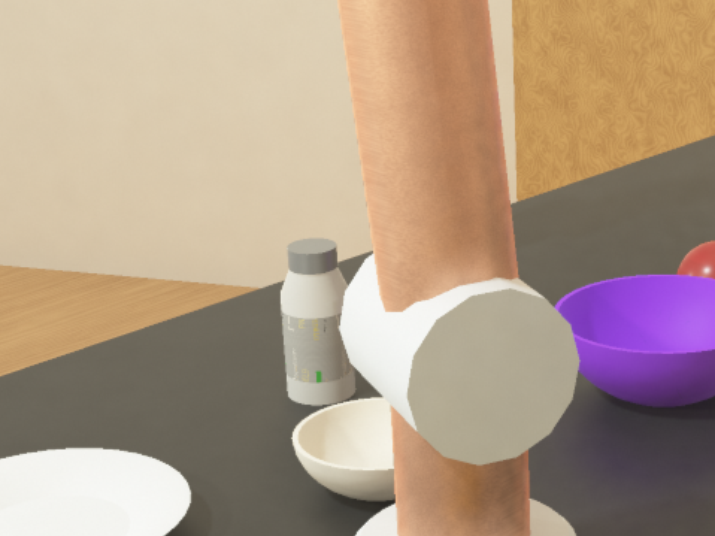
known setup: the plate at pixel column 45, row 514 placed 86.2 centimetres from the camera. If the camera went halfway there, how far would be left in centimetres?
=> 43.1
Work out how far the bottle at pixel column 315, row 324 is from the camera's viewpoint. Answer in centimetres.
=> 95.6
